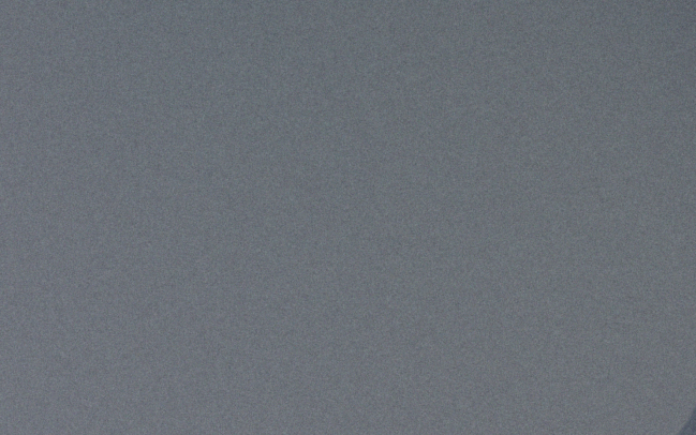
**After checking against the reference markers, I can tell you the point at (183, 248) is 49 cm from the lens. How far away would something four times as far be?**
196 cm

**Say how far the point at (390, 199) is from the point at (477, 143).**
1.8 cm

